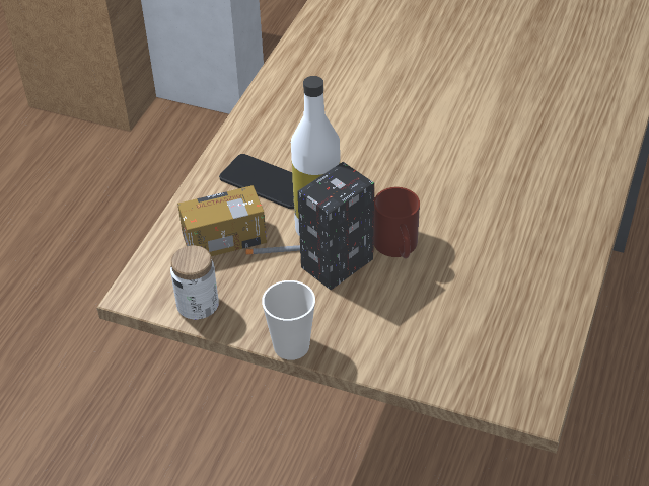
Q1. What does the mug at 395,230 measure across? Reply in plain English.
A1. Looks like 0.07 m.

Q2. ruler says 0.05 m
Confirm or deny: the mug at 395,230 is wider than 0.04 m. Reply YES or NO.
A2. YES

